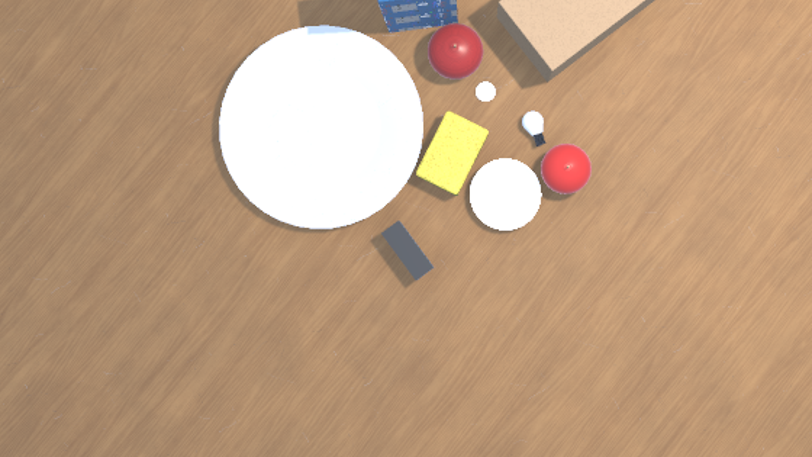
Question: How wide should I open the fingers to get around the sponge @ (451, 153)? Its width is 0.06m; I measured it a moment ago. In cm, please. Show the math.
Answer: True span = 6.0 cm (as stated)
There's nothing to calculate: the width is 6.0 cm.
